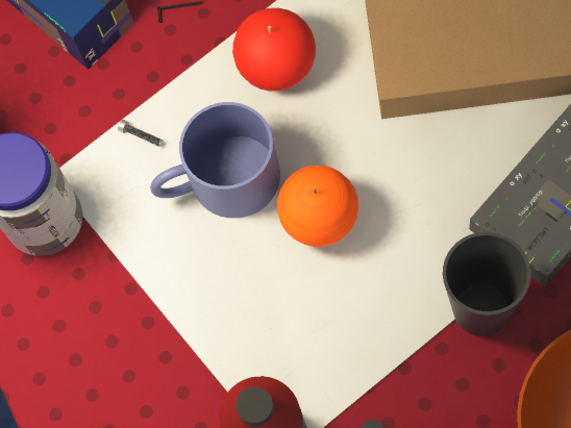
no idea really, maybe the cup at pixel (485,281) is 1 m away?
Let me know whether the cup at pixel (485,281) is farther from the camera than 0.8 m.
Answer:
yes
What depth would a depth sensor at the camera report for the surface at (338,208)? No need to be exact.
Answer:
It's about 1.3 m away.
